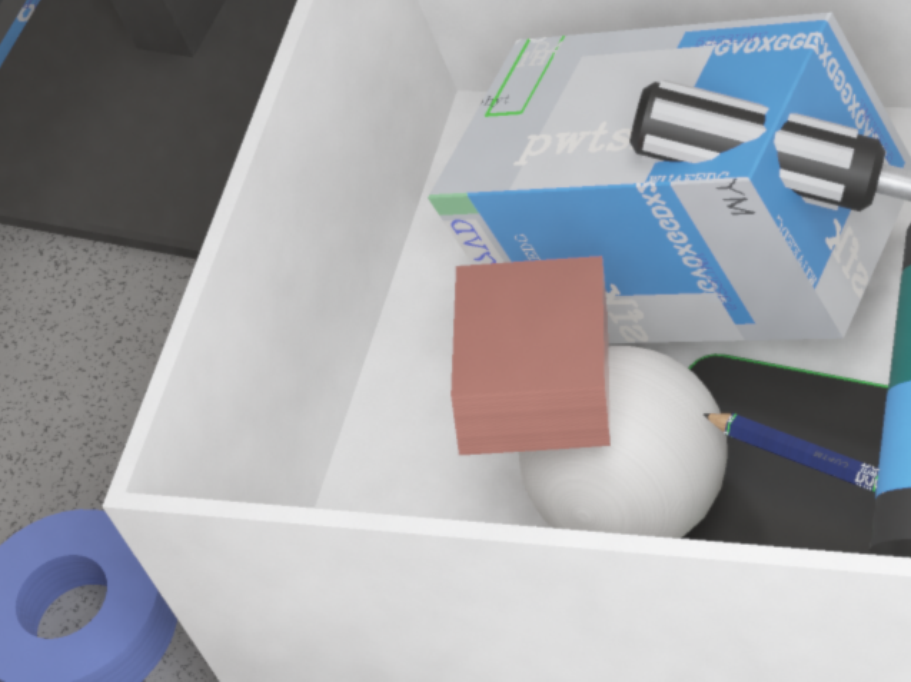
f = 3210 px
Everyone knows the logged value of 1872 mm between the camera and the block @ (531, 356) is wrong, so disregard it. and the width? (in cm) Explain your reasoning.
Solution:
Depth ≈ 96.1 cm
Edge pixels: (453, 361), (608, 350)
Apparent size = sqrt((608 - 453)^2 + (361 - 350)^2) = 155 px
Real size = depth * apparent size / focal length = 96.1 * 155 / 3210 = 4.6 cm
